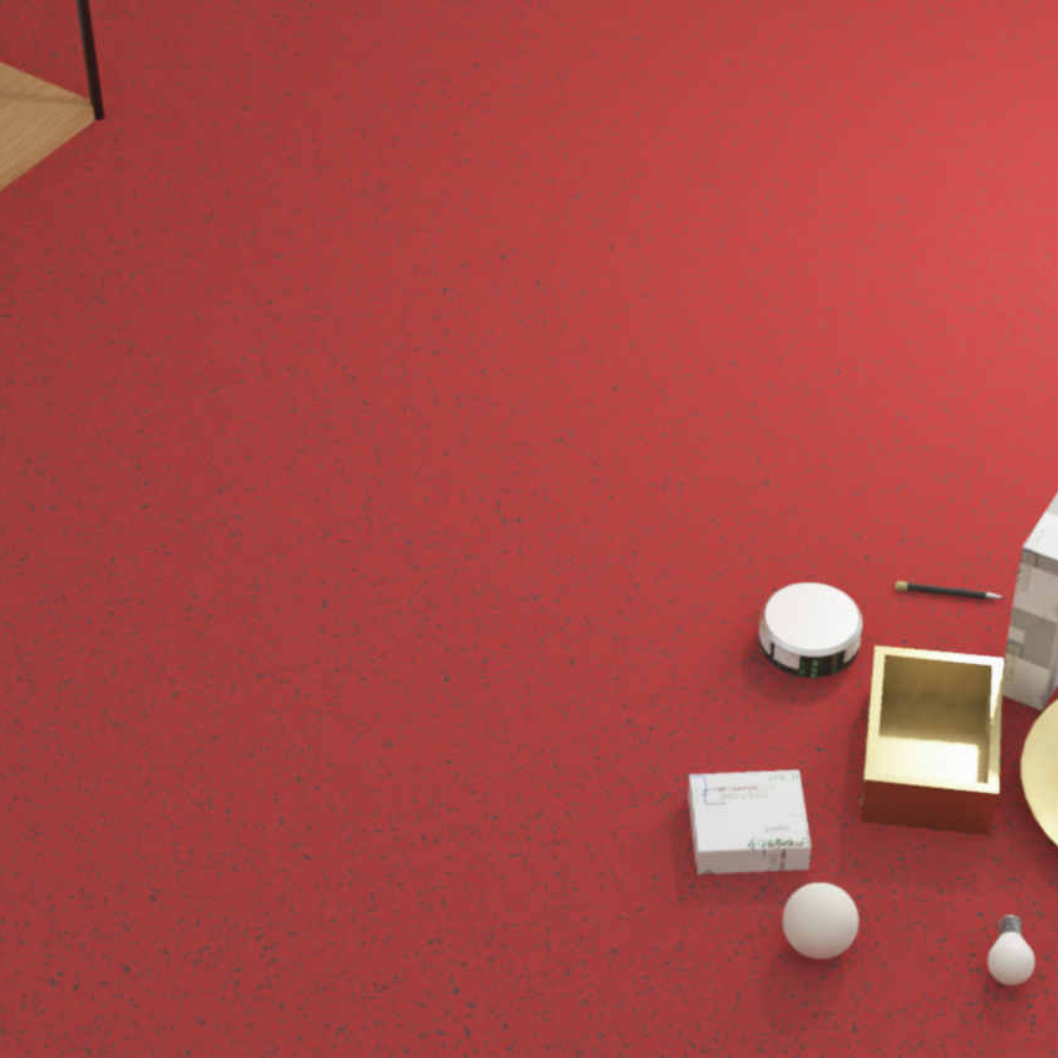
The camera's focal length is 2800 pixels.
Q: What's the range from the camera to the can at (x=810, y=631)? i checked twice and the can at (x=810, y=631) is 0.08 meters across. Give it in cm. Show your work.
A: Real size ≈ 8.0 cm (given)
Edge pixels: (760, 631), (861, 631)
Size in pixels = 861 - 760 = 101 px
Distance = focal length · real size / size in pixels = 2800 · 8.0 / 101 = 221.8 cm
